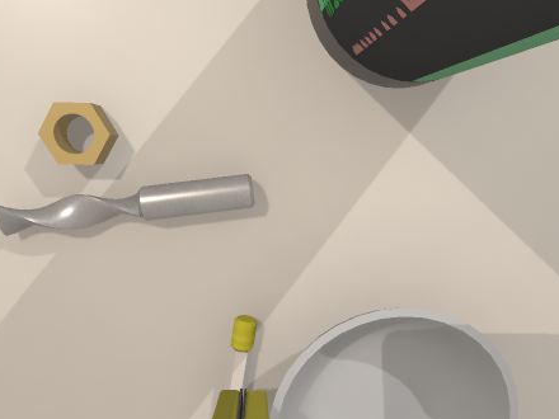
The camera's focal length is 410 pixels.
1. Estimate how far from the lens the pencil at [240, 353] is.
roughly 5.9 inches
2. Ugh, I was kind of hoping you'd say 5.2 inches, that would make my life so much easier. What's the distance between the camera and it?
roughly 5.9 inches
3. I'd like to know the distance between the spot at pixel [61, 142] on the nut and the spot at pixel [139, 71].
roughly 1.4 inches
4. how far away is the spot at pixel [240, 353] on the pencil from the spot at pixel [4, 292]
roughly 3.5 inches
